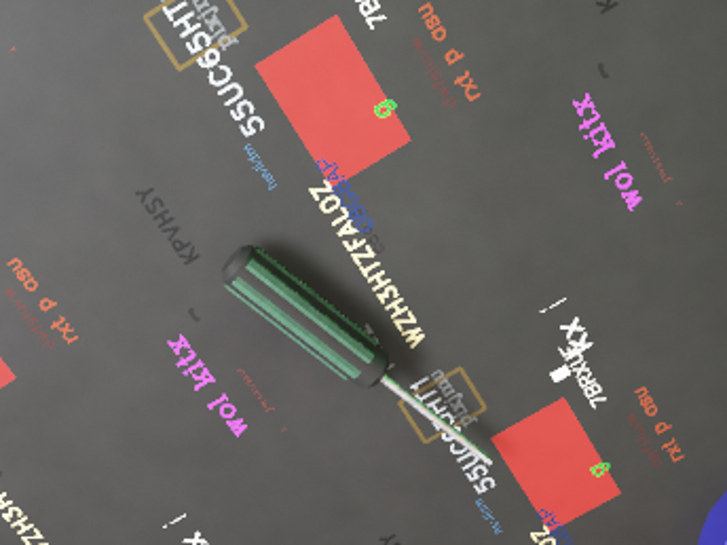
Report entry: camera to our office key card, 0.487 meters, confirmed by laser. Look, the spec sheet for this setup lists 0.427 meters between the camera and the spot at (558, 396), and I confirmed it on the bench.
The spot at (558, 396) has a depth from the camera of 0.427 meters.
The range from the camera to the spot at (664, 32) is 0.368 meters.
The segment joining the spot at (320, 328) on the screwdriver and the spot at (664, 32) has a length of 0.203 meters.
